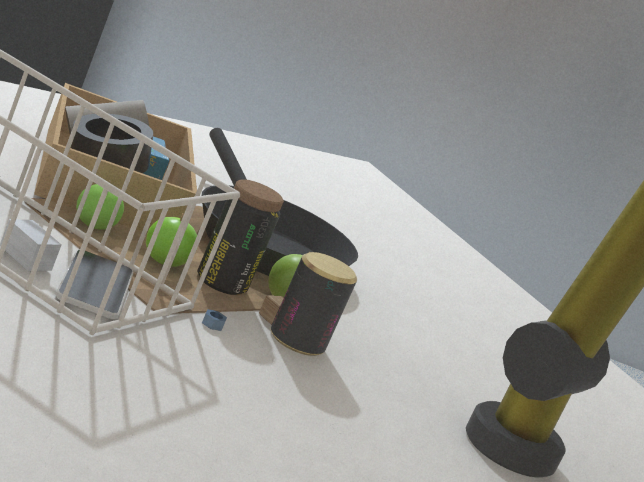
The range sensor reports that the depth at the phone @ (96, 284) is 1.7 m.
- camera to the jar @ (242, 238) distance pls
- 1.83 m
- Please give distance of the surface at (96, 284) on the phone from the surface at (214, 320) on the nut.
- 0.15 m
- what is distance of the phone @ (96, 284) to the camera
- 1.7 m
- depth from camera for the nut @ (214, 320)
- 1.74 m
